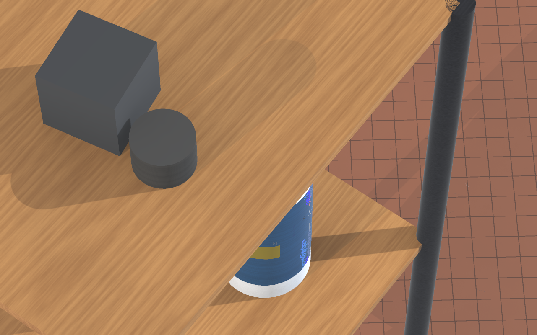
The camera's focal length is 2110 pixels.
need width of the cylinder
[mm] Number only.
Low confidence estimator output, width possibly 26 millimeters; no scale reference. 29
